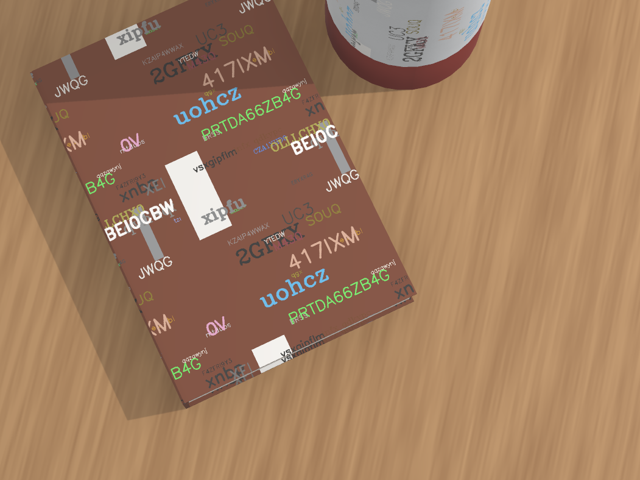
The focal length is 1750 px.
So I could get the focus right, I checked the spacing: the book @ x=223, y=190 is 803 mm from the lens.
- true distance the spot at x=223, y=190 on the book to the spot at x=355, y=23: 101 mm
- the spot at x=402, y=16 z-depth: 726 mm
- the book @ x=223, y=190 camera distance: 803 mm
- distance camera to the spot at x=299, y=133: 808 mm
